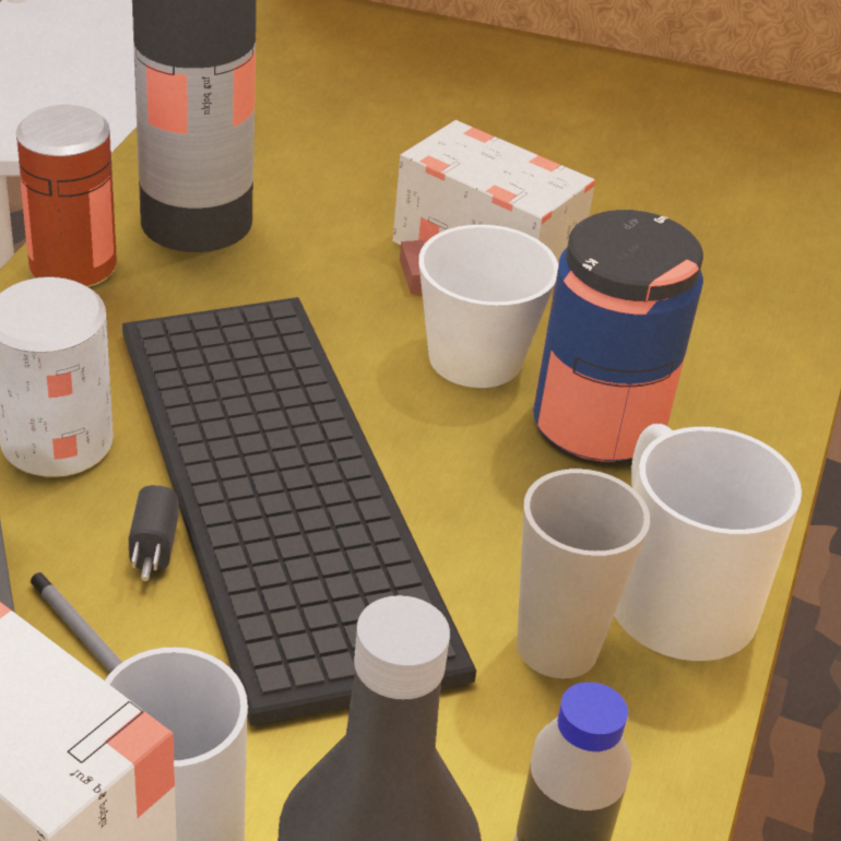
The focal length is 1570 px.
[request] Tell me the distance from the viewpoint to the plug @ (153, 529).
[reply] 36.4 inches.
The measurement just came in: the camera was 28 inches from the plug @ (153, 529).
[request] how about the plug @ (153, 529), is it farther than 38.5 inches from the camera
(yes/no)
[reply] No.
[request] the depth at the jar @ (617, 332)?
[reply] 28.5 inches.
